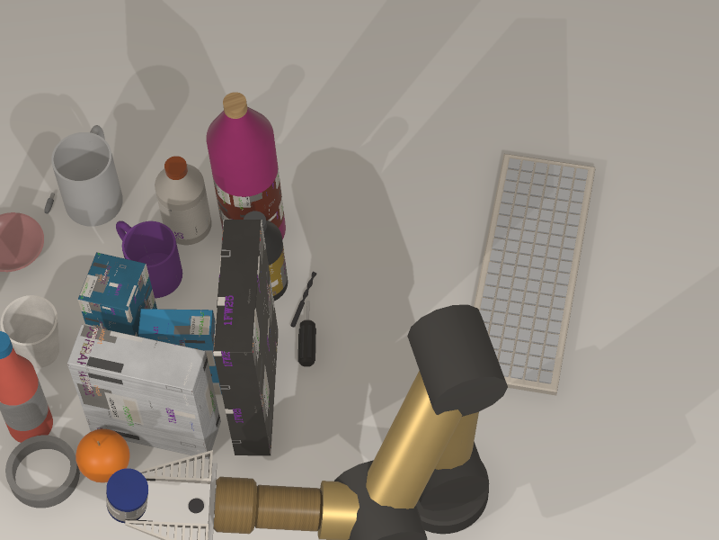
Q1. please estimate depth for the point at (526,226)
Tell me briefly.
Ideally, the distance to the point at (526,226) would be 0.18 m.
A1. I'd estimate 2.84 m.

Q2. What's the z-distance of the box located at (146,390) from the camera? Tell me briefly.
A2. I'd say 2.56 m.

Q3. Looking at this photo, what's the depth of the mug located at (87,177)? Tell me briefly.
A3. 2.92 m from the camera.

